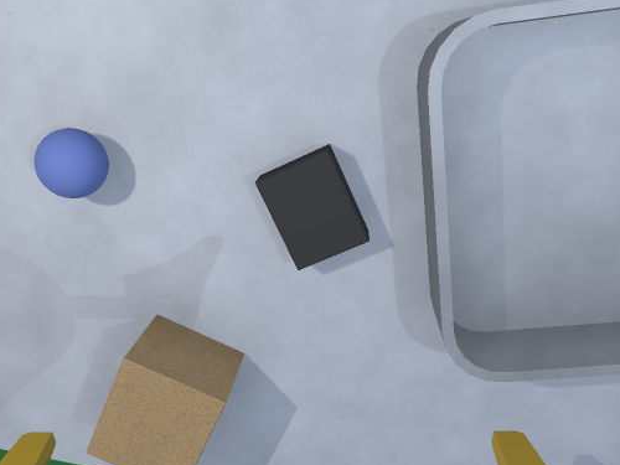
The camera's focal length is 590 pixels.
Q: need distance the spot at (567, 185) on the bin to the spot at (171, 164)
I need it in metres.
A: 0.248 metres
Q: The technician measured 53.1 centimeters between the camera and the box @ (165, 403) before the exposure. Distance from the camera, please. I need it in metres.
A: 0.531 metres
